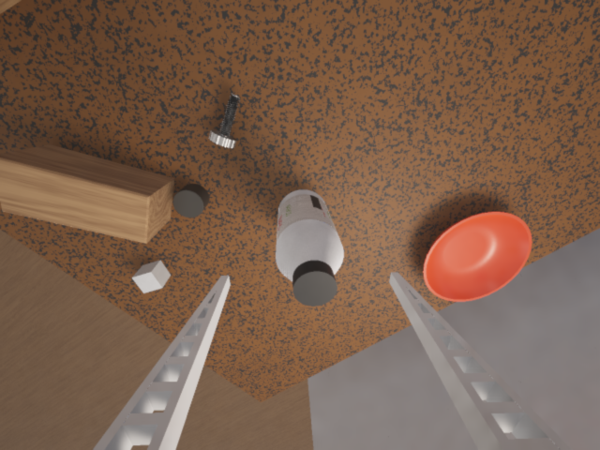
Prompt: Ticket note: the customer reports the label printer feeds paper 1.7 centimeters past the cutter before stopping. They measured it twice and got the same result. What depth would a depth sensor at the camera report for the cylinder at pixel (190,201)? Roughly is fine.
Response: 25 centimeters

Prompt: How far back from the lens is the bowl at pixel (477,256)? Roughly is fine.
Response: 32 centimeters

